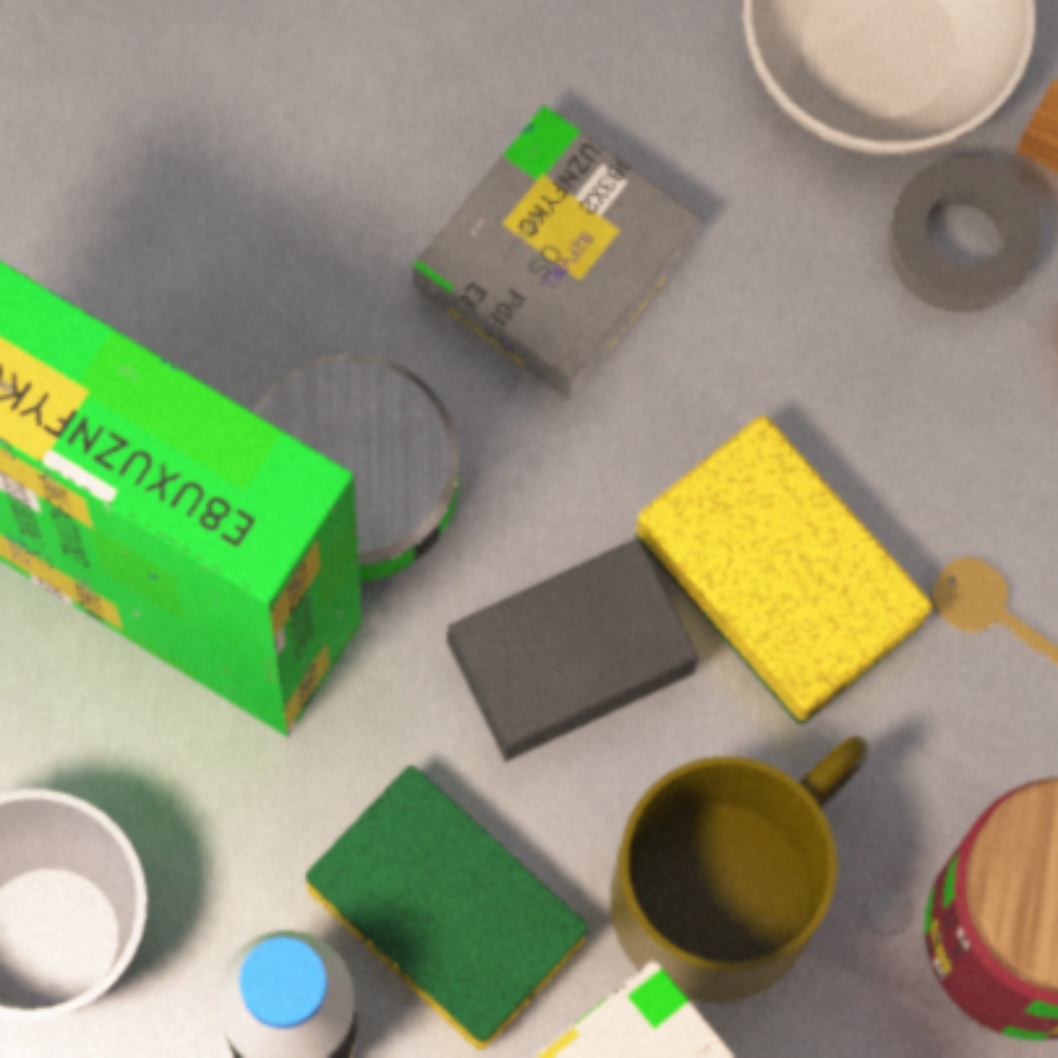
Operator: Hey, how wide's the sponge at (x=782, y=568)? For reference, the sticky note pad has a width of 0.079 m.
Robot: Around 0.07 m across.
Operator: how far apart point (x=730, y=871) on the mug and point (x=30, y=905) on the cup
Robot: My estimate is 0.27 m.
